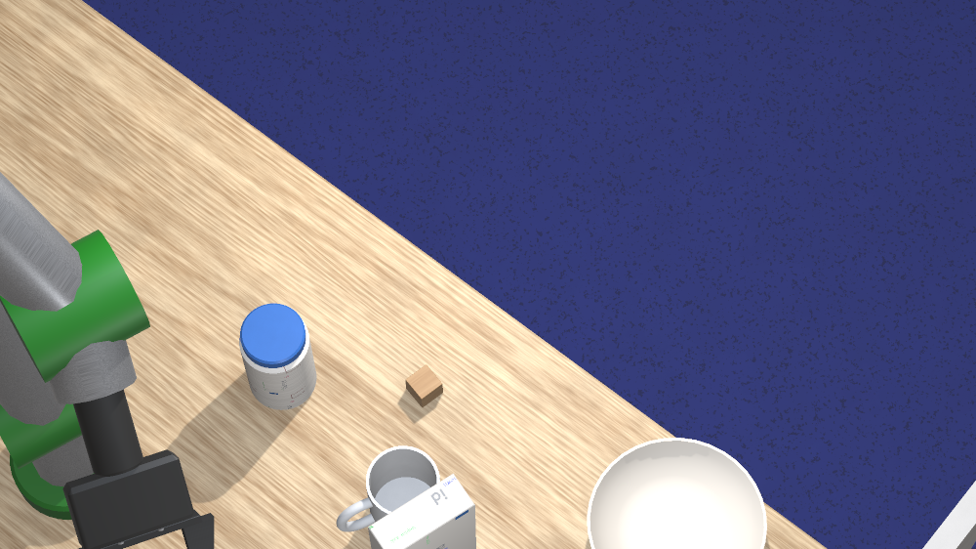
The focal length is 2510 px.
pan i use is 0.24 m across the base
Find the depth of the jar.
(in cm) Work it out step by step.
True size ~ 6.6 cm
Edges: (244, 365), (311, 348)
Apparent size = sqrt((311 - 244)**2 + (365 - 348)**2) = 69 px
Depth = focal length * true size / apparent size = 2510 * 6.6 / 69 = 240.1 cm
